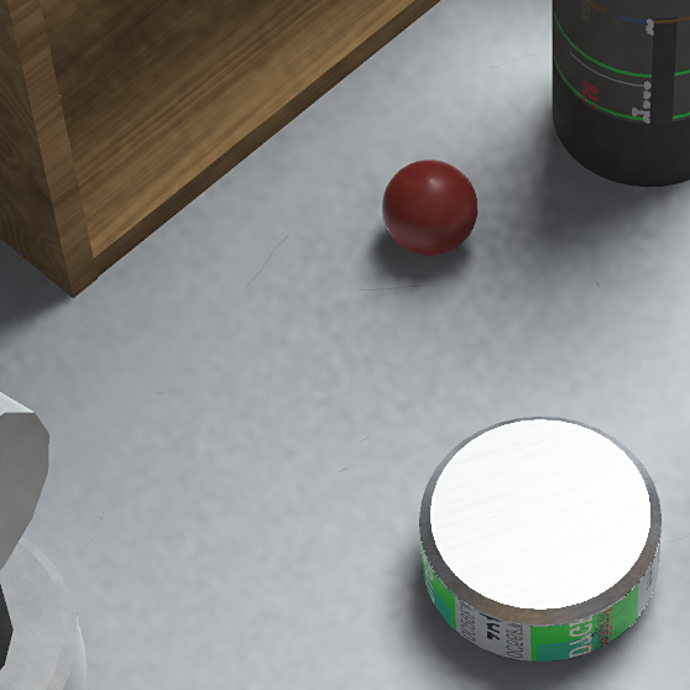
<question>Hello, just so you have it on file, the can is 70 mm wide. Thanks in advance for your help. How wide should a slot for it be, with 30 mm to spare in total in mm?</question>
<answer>100 mm</answer>
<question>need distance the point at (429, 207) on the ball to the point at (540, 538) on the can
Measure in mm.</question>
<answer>~127 mm</answer>
